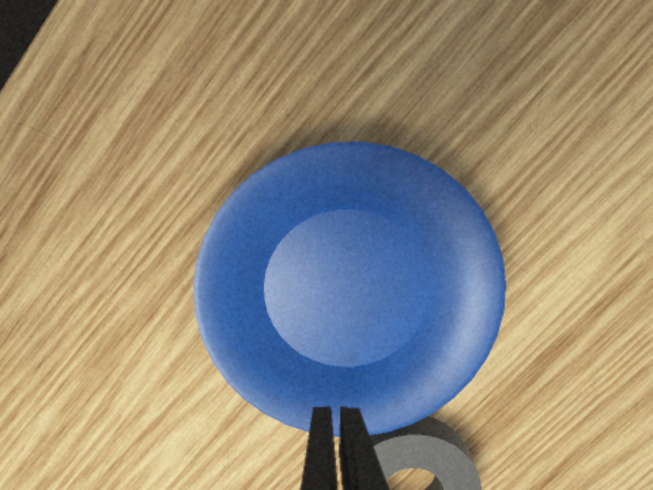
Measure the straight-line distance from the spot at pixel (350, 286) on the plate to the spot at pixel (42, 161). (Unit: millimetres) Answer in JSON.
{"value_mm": 162}
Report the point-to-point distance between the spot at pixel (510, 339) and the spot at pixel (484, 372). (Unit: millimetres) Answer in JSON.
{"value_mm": 22}
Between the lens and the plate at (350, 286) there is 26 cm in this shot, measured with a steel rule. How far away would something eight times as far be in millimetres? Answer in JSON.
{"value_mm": 2080}
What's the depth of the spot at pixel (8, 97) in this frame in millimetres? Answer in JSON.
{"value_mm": 239}
